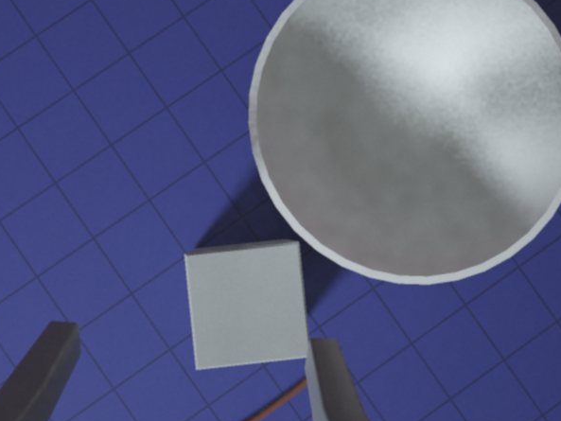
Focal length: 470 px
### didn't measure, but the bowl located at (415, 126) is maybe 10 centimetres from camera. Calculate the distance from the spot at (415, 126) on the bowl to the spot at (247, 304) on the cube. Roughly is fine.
~13 centimetres

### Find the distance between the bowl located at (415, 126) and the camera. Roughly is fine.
~24 centimetres

